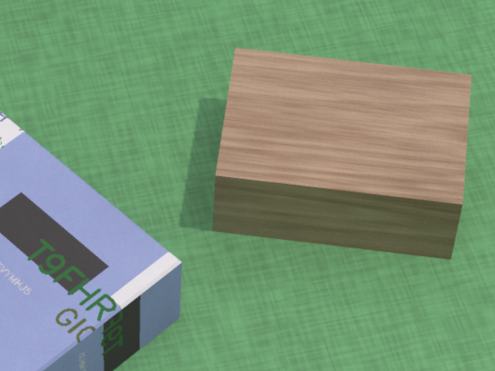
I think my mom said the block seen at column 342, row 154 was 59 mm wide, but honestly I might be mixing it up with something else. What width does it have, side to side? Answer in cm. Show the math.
Depth ≈ 62.2 cm
Edge pixels: (220, 138), (464, 167)
Apparent size = √((464 - 220)² + (167 - 138)²) = 246 px
Focal length ≈ 2110 px
Real size = depth × apparent size / focal length = 62.2 × 246 / 2110 = 7.3 cm
